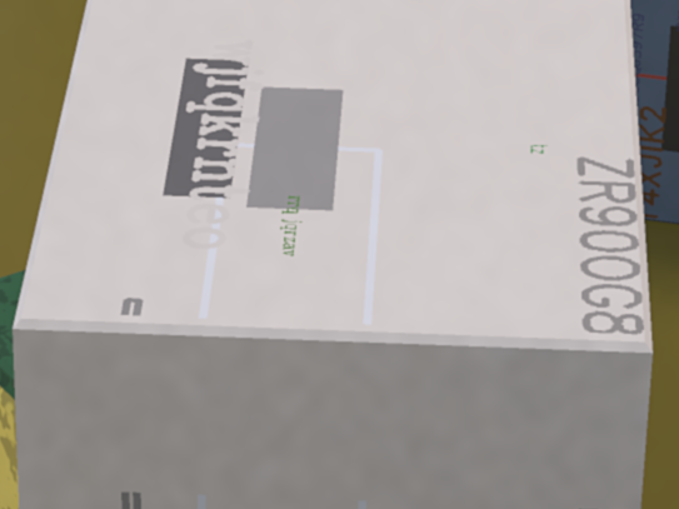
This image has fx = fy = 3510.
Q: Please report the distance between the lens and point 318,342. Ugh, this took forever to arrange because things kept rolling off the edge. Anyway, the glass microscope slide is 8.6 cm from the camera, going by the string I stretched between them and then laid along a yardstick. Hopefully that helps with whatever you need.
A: 36.1 cm
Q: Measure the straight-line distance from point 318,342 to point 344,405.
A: 0.8 cm
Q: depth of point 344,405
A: 36.5 cm
